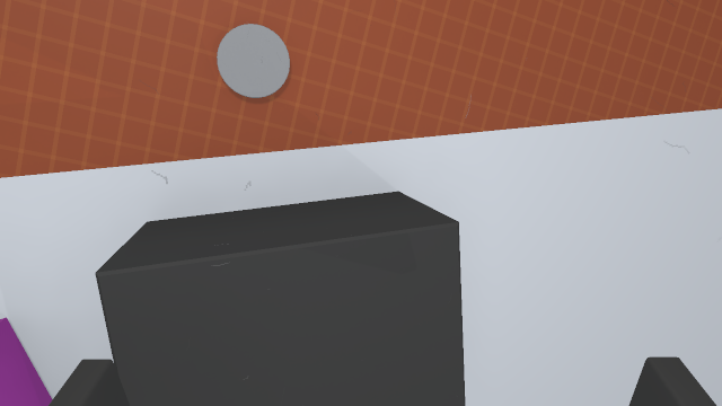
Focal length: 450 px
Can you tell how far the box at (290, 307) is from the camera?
I'd say 0.115 m.

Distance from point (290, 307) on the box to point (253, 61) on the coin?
0.085 m or so.

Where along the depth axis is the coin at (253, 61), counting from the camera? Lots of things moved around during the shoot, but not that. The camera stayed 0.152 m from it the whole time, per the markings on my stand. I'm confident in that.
From what you told me, 0.152 m.

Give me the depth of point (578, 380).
0.211 m from the camera.

